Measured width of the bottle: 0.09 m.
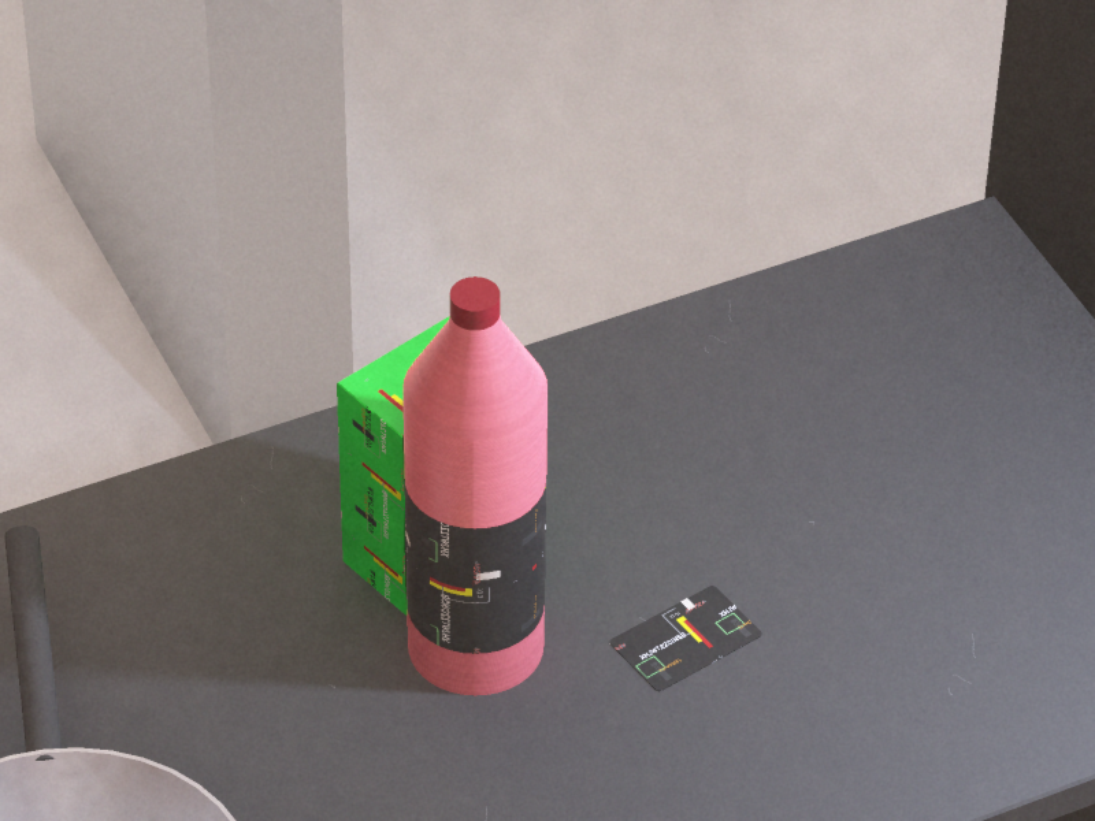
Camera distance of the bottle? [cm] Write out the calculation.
Actual size ≈ 9.0 cm (from the question)
Edges: (405, 485), (545, 485)
Size in the image = 545 - 405 = 140 px
Focal length ≈ 4150 px
Distance from the camera = focal length × actual size / size in the image = 4150 × 9.0 / 140 = 266.8 cm
